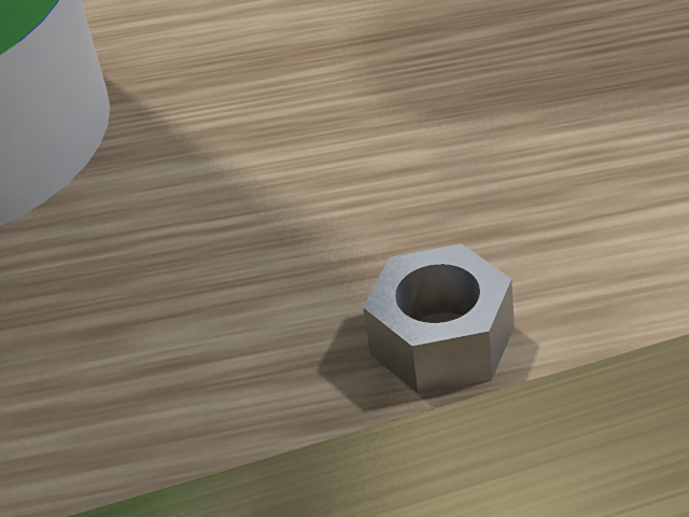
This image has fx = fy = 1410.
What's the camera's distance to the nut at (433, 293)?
It's about 28.5 centimetres away.
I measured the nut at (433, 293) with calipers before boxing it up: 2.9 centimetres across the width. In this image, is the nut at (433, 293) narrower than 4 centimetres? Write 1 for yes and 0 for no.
1
